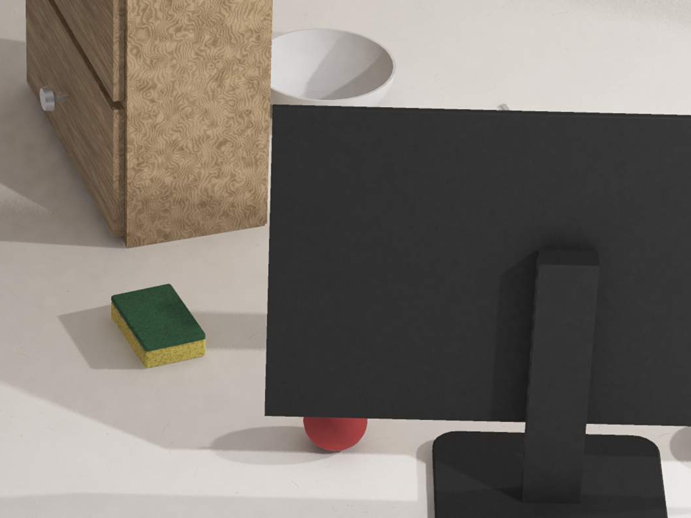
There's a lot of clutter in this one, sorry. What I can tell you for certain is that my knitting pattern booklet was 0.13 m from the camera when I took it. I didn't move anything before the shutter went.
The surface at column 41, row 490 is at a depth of 3.64 m.
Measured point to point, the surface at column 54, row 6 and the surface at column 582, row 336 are 0.84 m apart.
